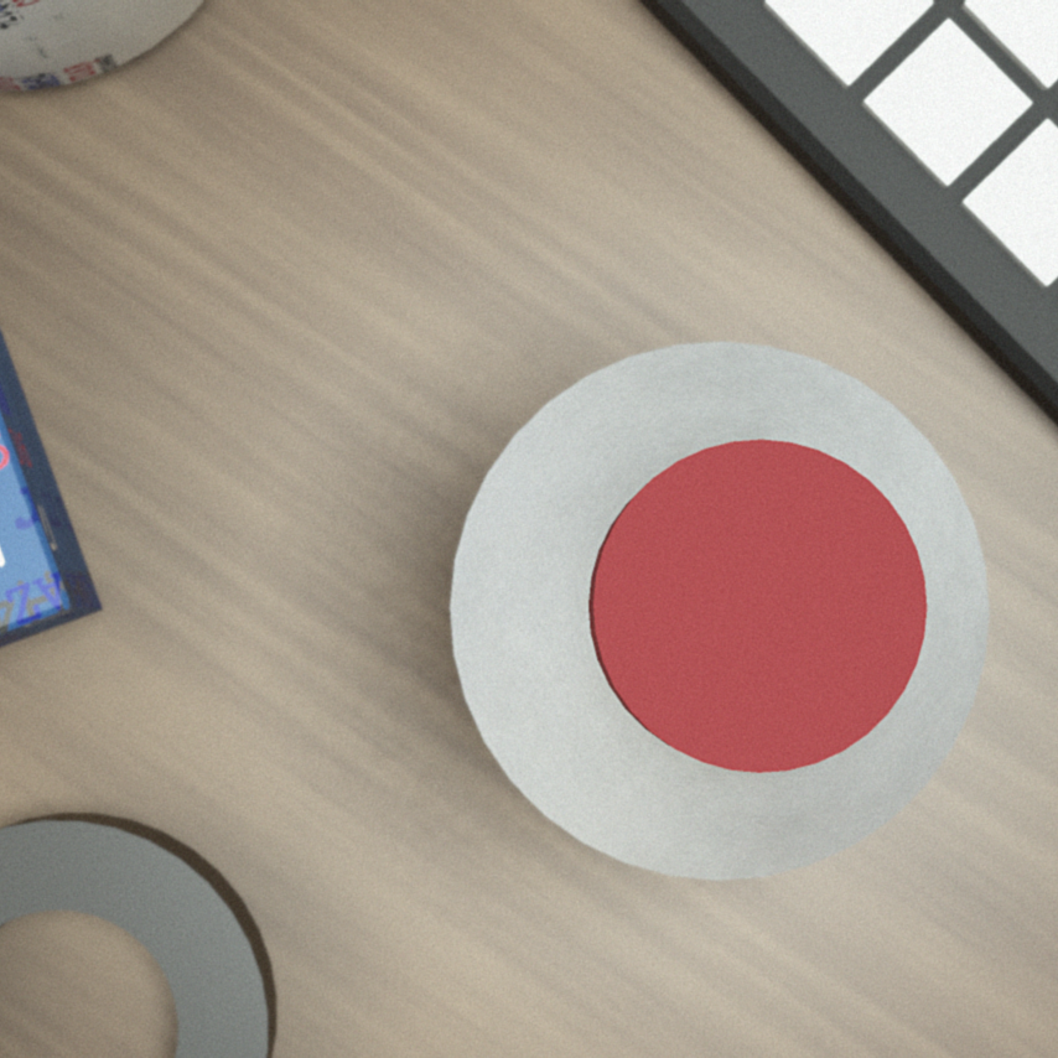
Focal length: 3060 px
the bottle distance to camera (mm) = 275
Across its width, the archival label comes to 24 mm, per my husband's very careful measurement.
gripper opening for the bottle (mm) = 56
